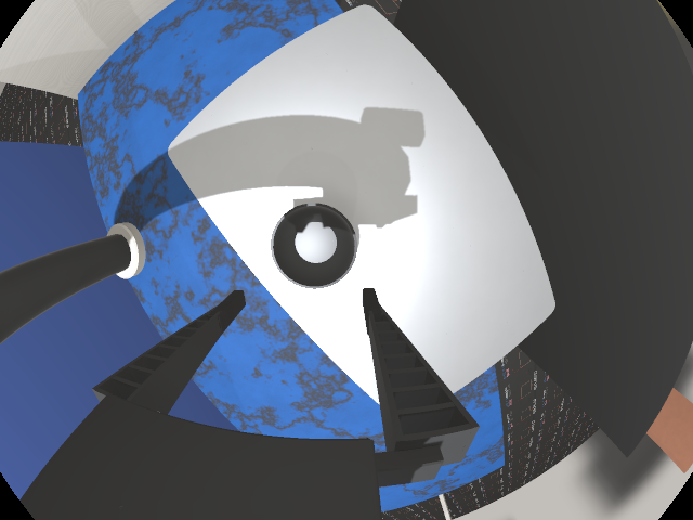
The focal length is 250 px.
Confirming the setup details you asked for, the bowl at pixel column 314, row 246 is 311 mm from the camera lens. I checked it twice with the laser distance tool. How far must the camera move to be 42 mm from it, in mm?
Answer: 269 mm
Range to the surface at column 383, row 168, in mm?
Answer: Approx. 295 mm
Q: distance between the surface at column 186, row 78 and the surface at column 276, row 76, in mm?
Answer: Approx. 146 mm
